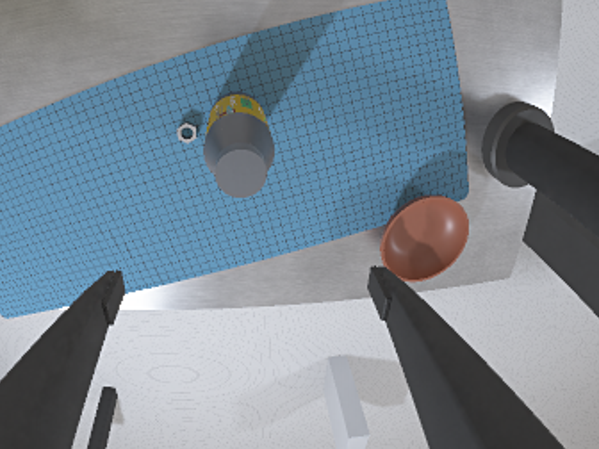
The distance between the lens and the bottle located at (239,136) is 0.24 m.
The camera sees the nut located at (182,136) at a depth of 0.34 m.
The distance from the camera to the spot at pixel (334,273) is 0.44 m.
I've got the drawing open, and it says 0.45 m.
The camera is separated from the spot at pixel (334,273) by 0.45 m.
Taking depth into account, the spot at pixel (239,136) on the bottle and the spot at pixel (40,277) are 0.31 m apart.
